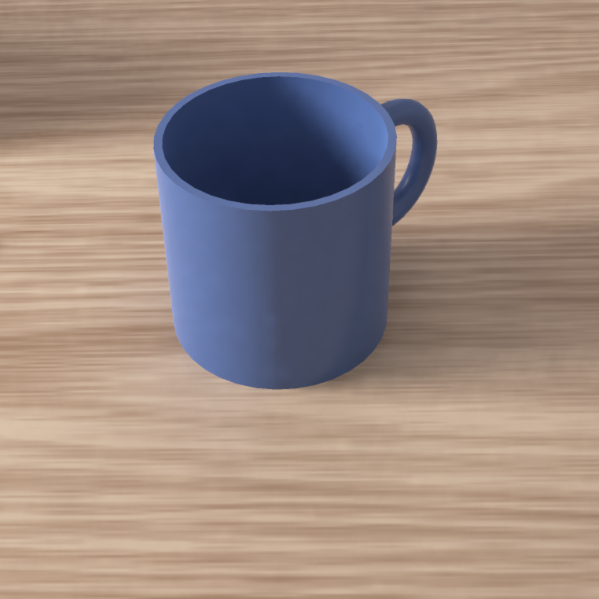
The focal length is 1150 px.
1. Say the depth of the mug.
38.3 centimeters
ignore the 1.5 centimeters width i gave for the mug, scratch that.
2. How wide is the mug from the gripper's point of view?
8.6 centimeters
